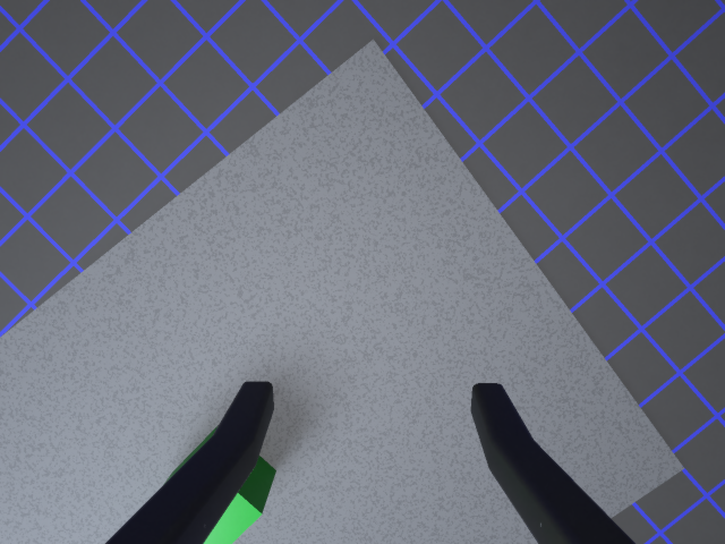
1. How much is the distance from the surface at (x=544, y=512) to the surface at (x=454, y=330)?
14.3 cm
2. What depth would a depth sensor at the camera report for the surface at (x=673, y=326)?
25 cm
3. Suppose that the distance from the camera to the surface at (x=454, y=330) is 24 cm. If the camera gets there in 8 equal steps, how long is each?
3 cm
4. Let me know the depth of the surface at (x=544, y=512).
10.4 cm
